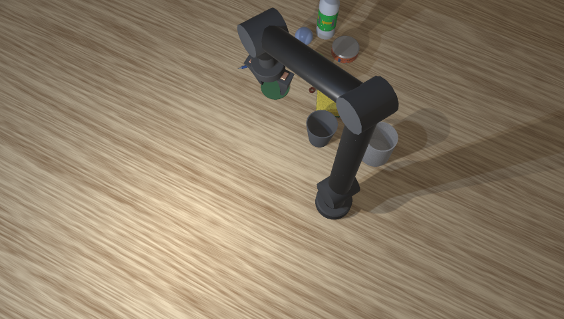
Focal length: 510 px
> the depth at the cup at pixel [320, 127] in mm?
1494 millimetres.
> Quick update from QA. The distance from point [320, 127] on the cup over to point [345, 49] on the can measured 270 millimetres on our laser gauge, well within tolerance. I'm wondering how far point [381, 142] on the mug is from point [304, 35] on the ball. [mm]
405 millimetres.
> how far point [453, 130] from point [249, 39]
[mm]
754 millimetres.
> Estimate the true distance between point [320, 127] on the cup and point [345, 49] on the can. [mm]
270 millimetres.
